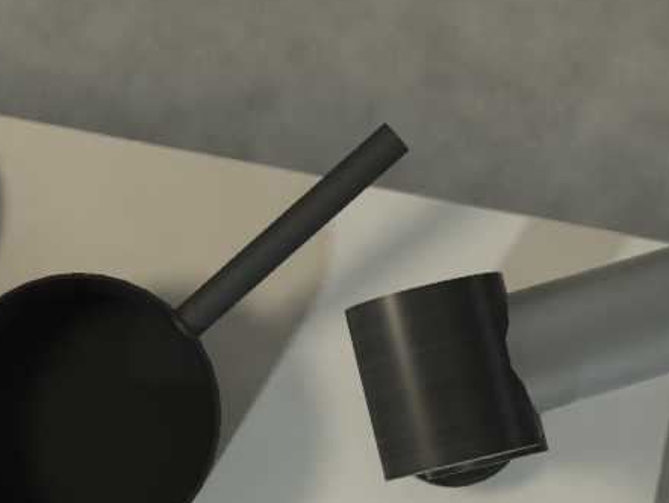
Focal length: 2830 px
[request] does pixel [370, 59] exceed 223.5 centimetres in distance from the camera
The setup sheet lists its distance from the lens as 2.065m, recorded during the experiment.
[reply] no
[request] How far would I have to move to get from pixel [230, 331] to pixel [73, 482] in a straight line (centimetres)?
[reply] 11.1 centimetres
